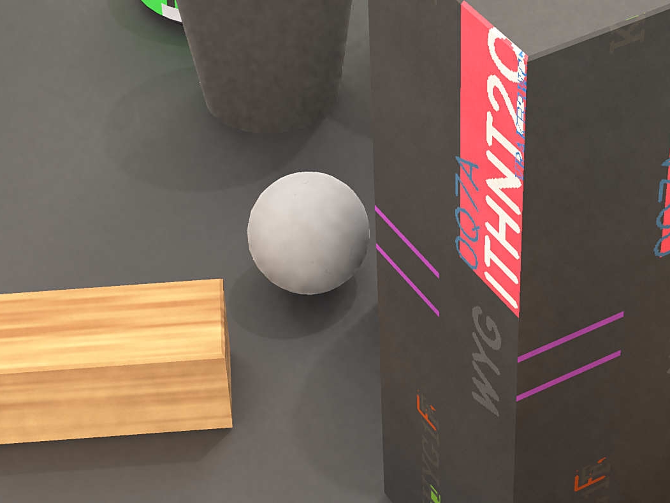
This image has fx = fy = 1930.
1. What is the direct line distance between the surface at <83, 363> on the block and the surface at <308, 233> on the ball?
Approximately 3.6 inches
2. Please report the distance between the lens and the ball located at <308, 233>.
Approximately 25.7 inches
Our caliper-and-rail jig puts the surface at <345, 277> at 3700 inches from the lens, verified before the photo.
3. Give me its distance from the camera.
3700 inches can't be right. It looks like about 26.3 inches.
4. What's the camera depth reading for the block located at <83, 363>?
Approximately 24.1 inches
